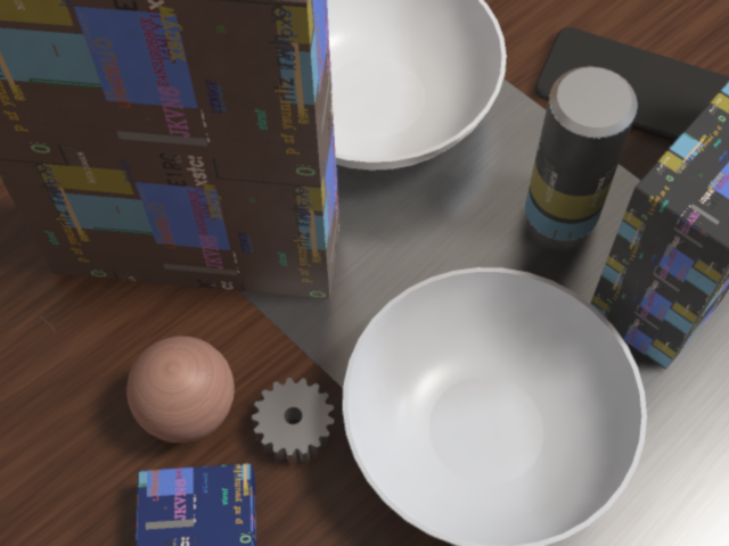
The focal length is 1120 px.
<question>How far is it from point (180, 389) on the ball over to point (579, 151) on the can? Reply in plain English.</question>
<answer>A string stretched from point (180, 389) on the ball to point (579, 151) on the can would measure 28.2 cm.</answer>
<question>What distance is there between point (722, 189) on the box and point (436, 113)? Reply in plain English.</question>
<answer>From point (722, 189) on the box to point (436, 113) it is 26.9 cm.</answer>
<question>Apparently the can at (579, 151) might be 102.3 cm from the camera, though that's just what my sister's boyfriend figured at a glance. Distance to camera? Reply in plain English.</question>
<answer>The distance from the camera to the can at (579, 151) is 68.9 cm.</answer>
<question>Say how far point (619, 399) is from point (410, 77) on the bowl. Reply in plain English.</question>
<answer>The distance from point (410, 77) on the bowl to point (619, 399) is 30.1 cm.</answer>
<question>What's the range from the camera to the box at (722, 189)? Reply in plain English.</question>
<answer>Along the camera's viewing axis, the box at (722, 189) is 61.9 cm out.</answer>
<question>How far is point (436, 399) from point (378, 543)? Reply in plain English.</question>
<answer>Between point (436, 399) and point (378, 543), the distance is 10 cm.</answer>
